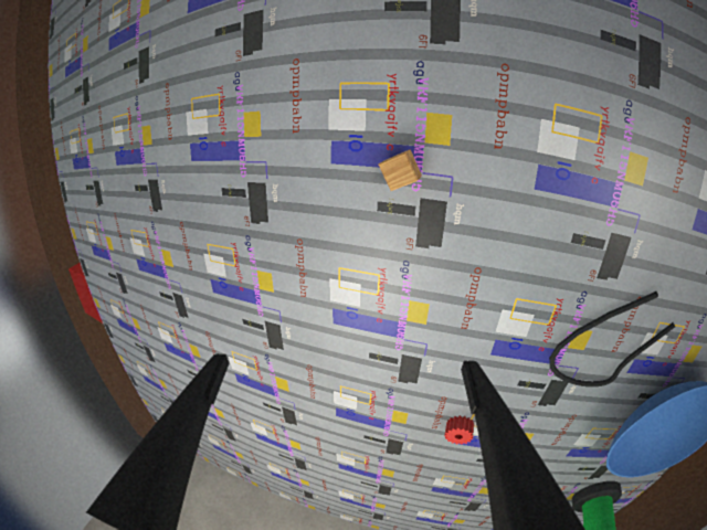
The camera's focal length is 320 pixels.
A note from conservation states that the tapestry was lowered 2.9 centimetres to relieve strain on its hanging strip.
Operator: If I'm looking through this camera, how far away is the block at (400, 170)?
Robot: approximately 22.1 centimetres
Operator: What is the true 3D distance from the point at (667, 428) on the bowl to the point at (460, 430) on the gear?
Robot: approximately 30.4 centimetres
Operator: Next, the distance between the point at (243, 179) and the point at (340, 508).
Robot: approximately 69.7 centimetres
